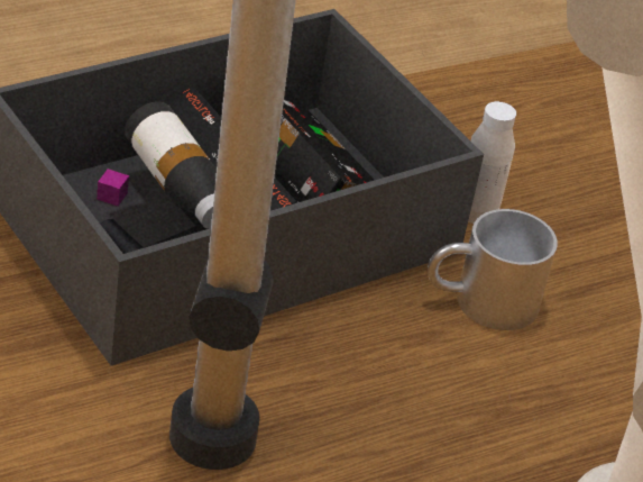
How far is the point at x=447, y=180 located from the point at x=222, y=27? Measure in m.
approximately 1.69 metres

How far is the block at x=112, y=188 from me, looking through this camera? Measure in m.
approximately 1.75 metres

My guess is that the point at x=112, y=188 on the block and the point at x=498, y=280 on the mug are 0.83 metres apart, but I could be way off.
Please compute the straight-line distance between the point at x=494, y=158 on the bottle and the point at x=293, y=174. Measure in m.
approximately 0.2 metres

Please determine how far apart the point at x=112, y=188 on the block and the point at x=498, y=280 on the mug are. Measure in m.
approximately 0.38 metres

